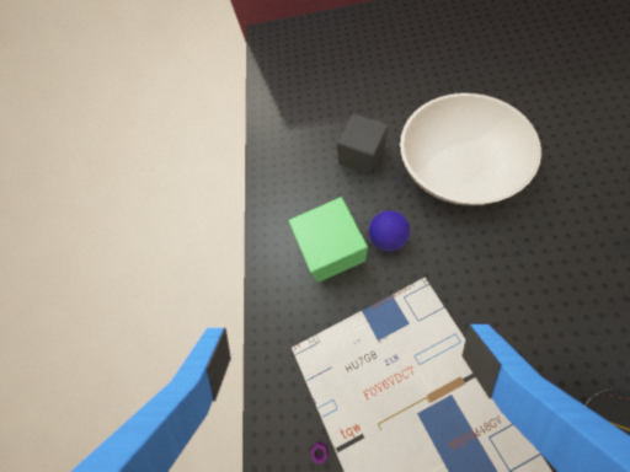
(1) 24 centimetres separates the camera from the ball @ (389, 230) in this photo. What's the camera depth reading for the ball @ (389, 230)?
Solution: 24 centimetres.
